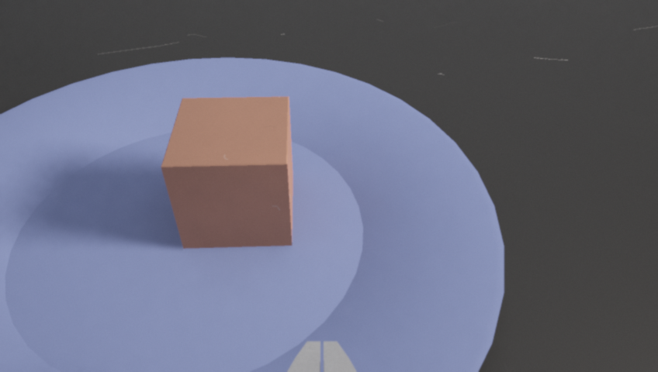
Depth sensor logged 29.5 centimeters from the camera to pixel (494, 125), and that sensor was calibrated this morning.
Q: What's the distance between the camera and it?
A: The camera is 29.5 centimeters from pixel (494, 125).
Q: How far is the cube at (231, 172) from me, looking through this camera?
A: That's 19 centimeters.
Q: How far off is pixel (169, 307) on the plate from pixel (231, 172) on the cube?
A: I get 5.8 centimeters.
